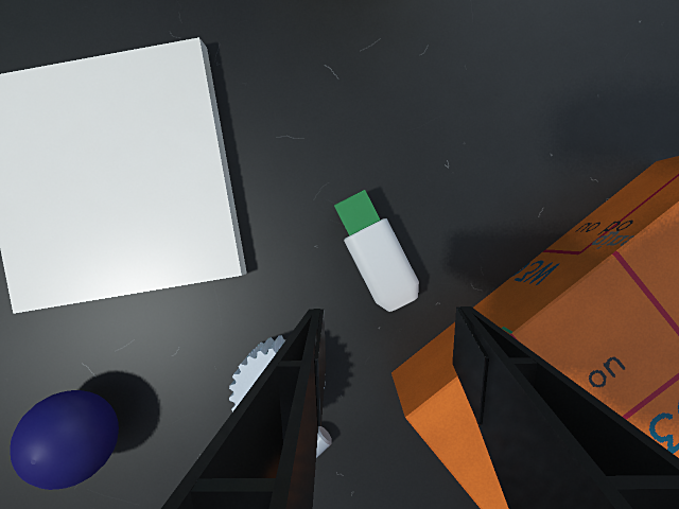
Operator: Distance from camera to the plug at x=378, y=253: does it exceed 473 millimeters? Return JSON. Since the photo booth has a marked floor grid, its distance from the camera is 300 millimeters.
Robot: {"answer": false}
